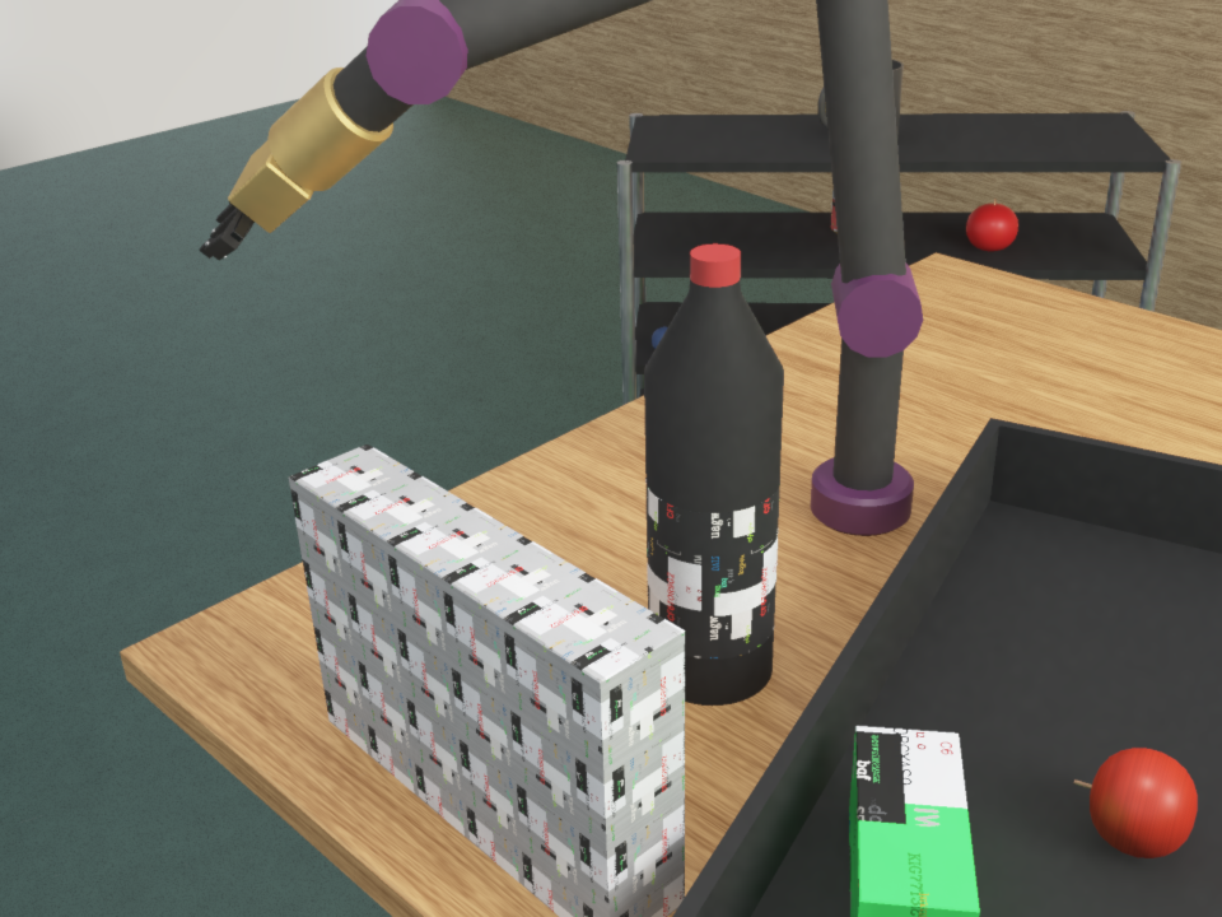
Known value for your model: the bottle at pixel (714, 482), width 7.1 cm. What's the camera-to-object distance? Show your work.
True span = 7.1 cm (given)
Endpoints: (646, 475), (779, 475)
Span in the image = 779 - 646 = 133 px
Focal length ≈ 1350 px
Depth = focal length * true span / span in the image = 1350 * 7.1 / 133 = 72.1 cm
